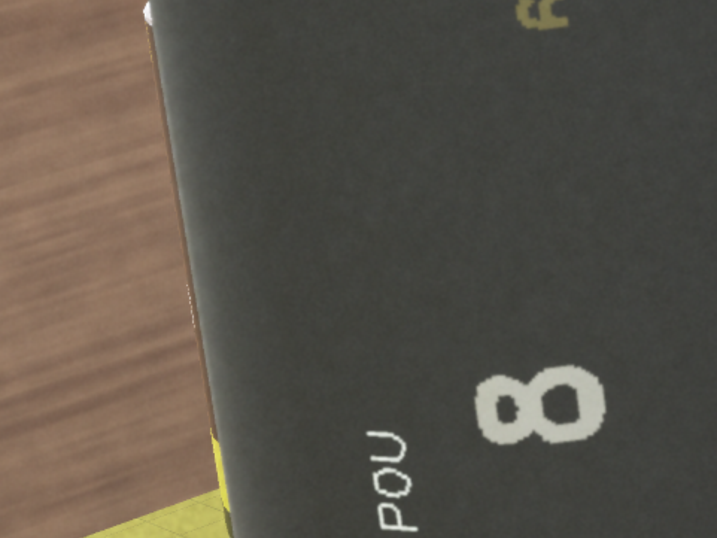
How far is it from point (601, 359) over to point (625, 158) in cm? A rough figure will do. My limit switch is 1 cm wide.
Approx. 2 cm
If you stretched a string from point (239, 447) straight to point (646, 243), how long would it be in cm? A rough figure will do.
Approx. 6 cm
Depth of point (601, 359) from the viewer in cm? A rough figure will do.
Approx. 37 cm
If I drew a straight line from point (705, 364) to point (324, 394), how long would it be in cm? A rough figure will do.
Approx. 4 cm
